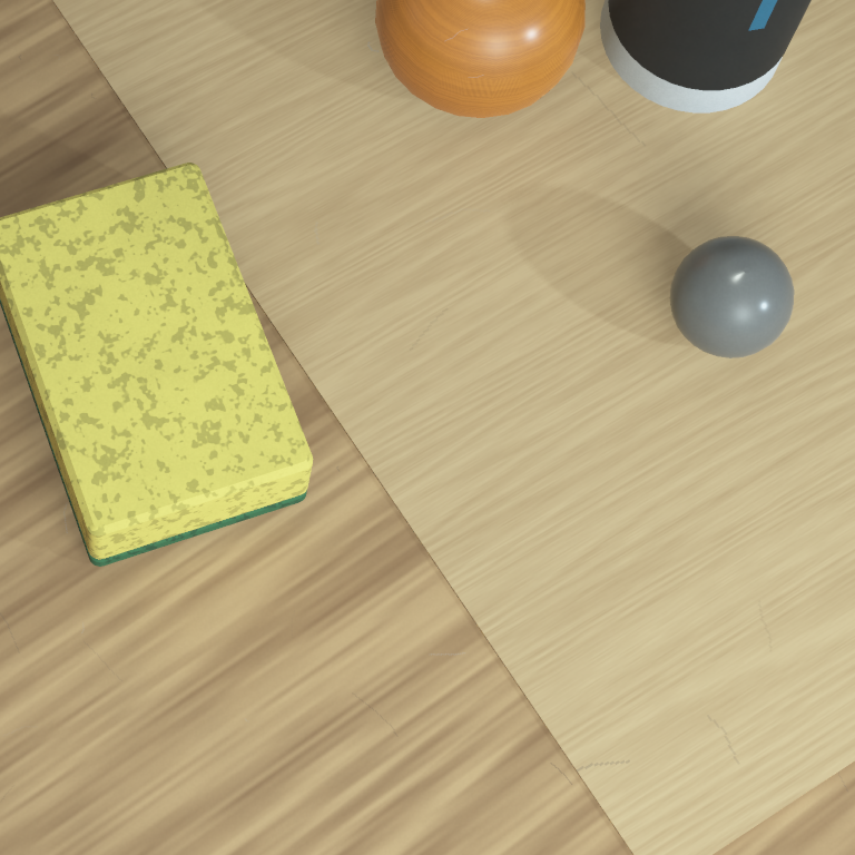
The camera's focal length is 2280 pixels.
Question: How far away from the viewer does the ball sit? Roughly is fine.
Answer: 70 cm

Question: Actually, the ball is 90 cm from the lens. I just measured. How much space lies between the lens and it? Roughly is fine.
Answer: 90 cm

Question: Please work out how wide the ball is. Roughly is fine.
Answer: 5 cm

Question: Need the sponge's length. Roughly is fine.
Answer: 14 cm

